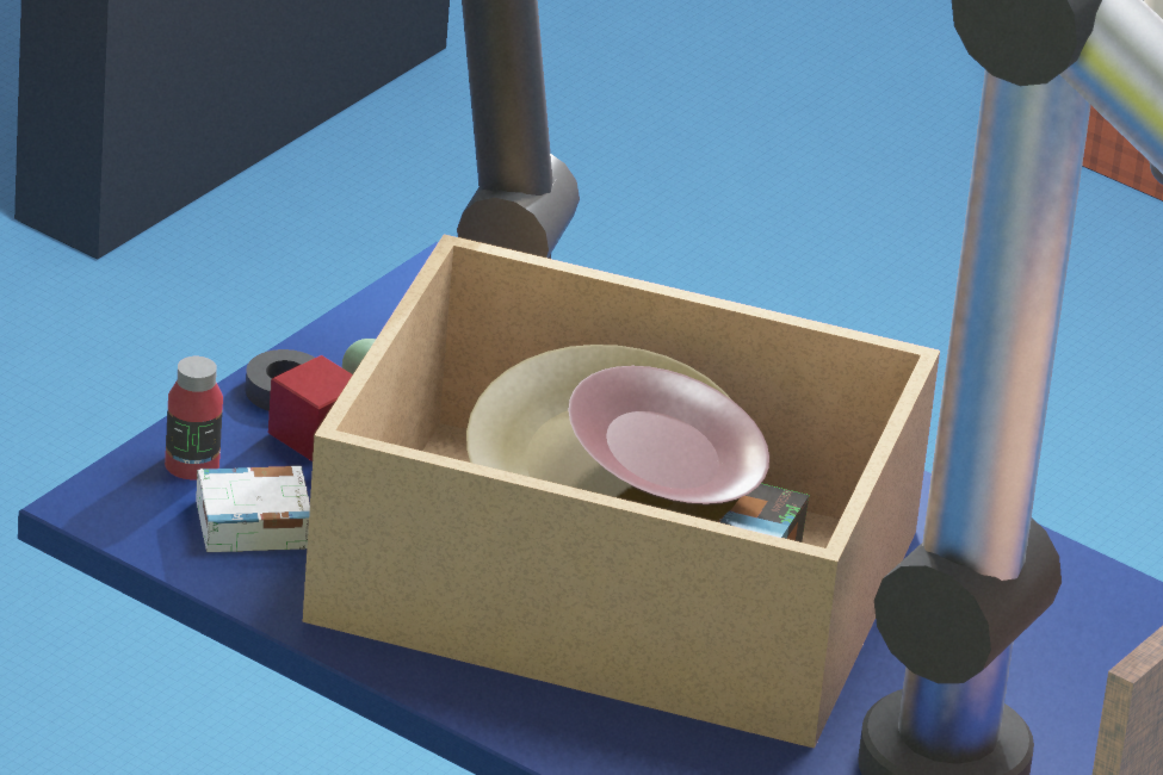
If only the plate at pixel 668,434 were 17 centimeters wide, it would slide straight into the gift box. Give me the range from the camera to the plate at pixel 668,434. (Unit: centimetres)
445 centimeters.
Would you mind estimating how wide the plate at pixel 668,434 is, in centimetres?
16 centimeters.
